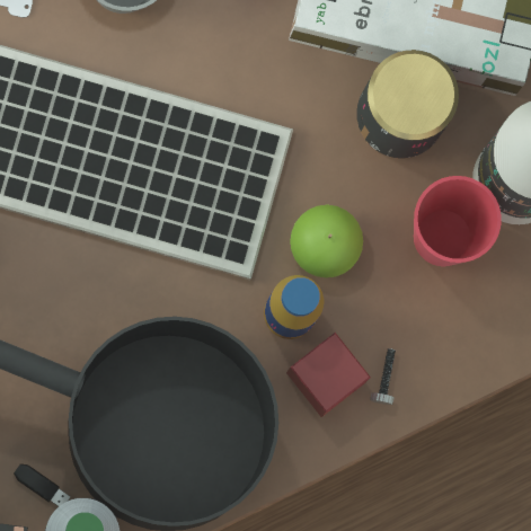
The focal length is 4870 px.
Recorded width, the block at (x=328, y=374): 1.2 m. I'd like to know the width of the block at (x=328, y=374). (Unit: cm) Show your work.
1.2 m can't be right, so I'll go by the picture.
Distance from the camera ≈ 398.5 cm
Endpoints: (304, 393), (352, 355)
Apparent size = √((352 - 304)² + (393 - 355)²) = 61 px
True size = distance from the camera · apparent size / focal length = 398.5 · 61 / 4870 = 5.0 cm
